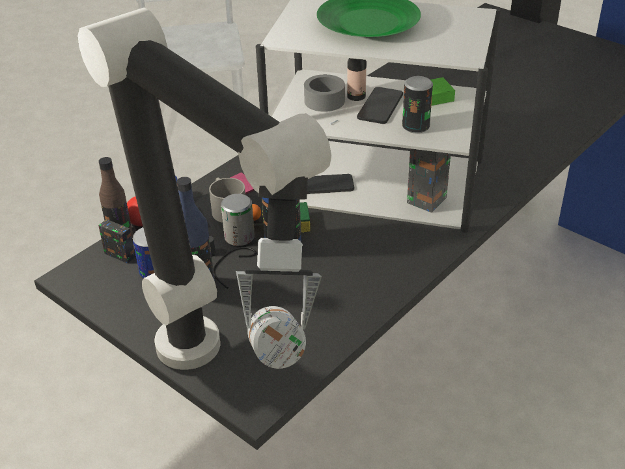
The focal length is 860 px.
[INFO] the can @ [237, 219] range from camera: 205 centimetres.
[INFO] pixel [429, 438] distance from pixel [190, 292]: 124 centimetres.
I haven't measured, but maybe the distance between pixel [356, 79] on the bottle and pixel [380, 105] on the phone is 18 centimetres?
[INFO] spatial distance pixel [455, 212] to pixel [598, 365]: 103 centimetres.
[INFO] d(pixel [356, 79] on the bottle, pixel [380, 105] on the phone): 9 centimetres.
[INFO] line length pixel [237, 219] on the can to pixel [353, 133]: 34 centimetres.
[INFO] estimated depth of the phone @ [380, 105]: 216 centimetres.
